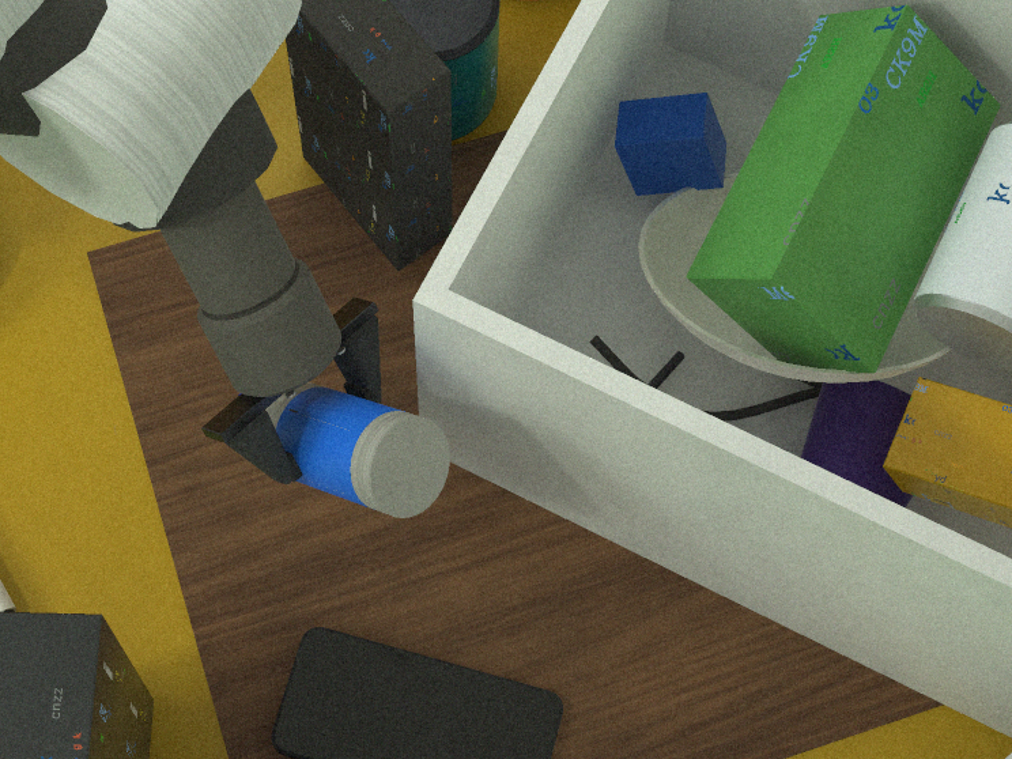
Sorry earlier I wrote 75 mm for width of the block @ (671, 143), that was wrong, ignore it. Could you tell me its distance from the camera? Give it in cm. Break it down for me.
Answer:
Physical size: about 6.1 cm
Opposite edges: (615, 149), (723, 139)
Size in the image = sqrt((723 - 615)^2 + (149 - 139)^2) = 108 px
Focal length: about 2250 px
Depth = focal length * physical size / size in the image = 2250 * 6.1 / 108 = 127.1 cm
